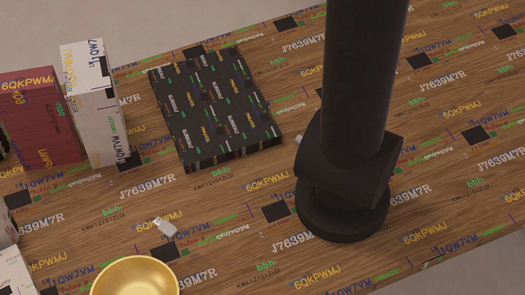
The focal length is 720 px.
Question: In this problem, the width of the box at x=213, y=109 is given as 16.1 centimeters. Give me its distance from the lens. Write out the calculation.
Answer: True size ~ 16.1 cm (from the question)
Edges: (167, 125), (259, 89)
Apparent size = sqrt((259 - 167)**2 + (125 - 89)**2) = 99 px
Distance from the camera = focal length * true size / apparent size = 720 * 16.1 / 99 = 117.1 cm
